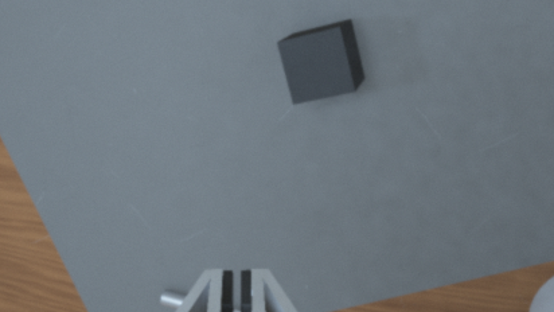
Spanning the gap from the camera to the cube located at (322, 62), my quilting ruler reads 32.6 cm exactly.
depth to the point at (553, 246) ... 35.6 cm.
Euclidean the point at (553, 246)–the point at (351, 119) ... 12.3 cm.
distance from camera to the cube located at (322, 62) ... 32.6 cm.
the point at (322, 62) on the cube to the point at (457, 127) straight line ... 8 cm.
